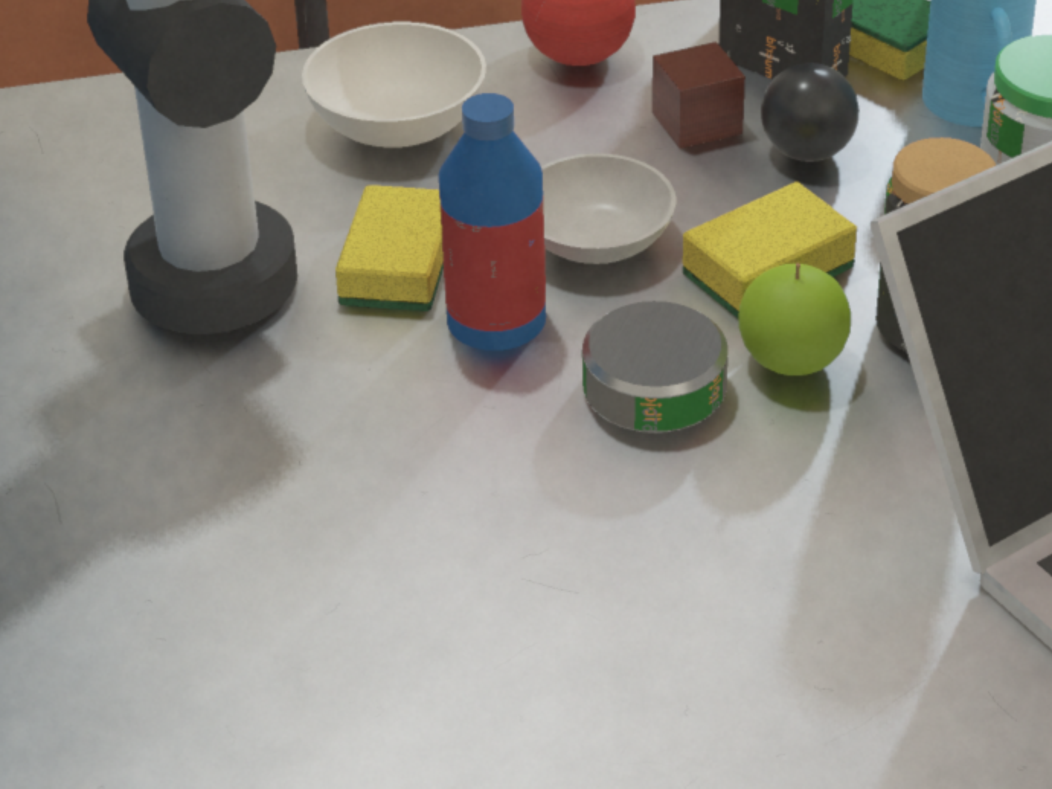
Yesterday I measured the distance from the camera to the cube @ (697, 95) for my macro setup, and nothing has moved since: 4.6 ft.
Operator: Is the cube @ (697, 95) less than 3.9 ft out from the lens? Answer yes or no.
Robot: no
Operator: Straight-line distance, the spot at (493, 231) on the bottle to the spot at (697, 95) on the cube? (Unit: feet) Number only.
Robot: 0.8
